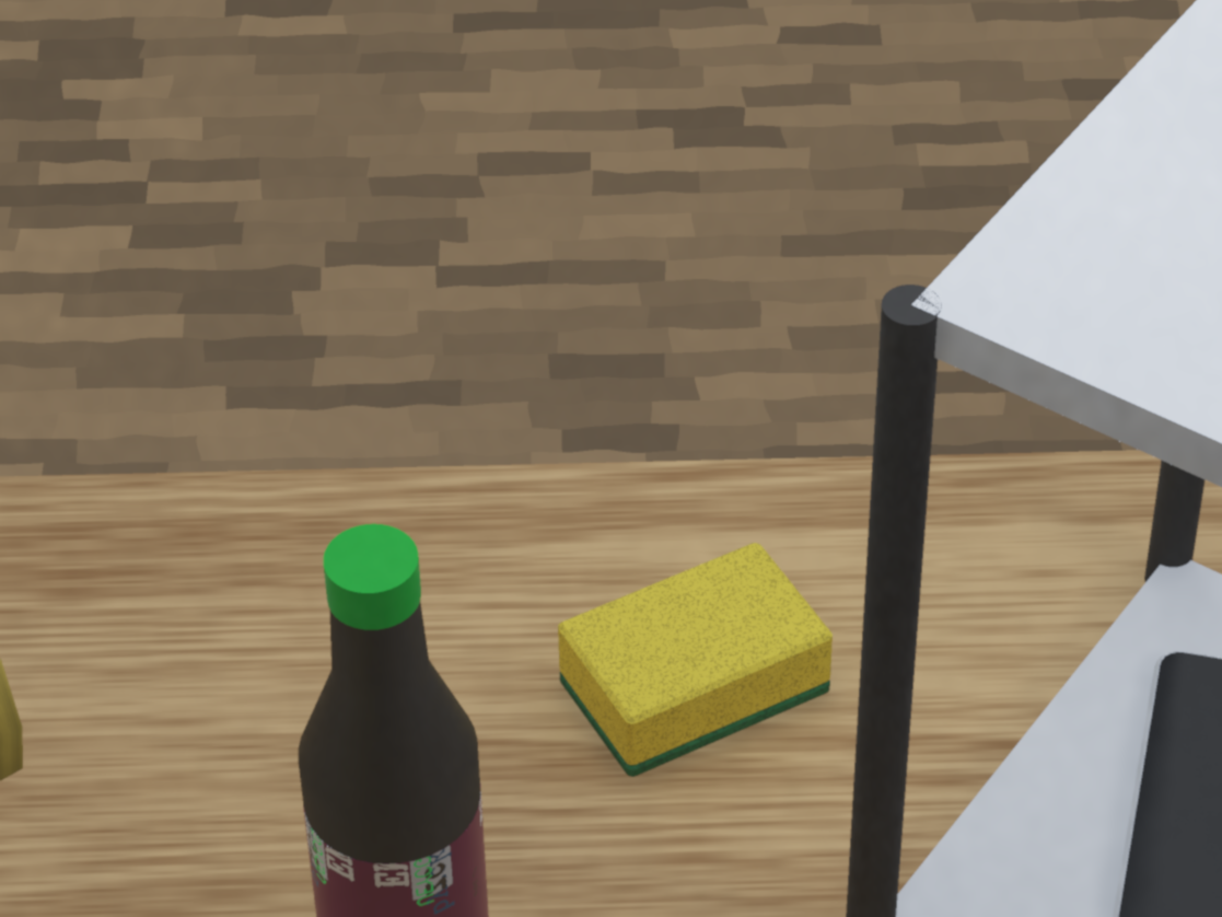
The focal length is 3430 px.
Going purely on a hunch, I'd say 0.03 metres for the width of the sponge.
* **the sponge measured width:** 0.07 metres
